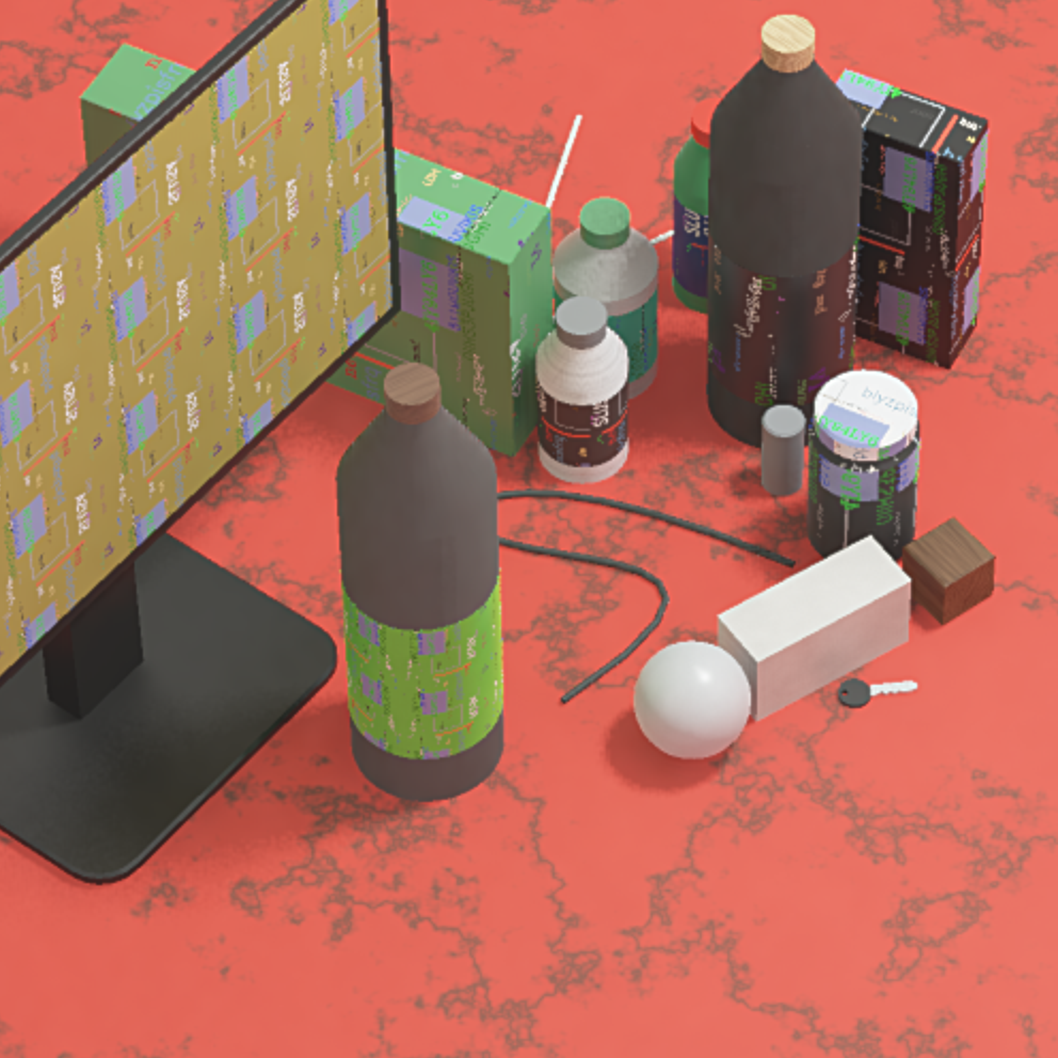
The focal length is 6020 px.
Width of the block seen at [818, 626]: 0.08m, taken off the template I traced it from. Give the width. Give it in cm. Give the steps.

Actual size = 8.0 cm (from the question)
No estimate is needed, so the answer is 8.0 cm.
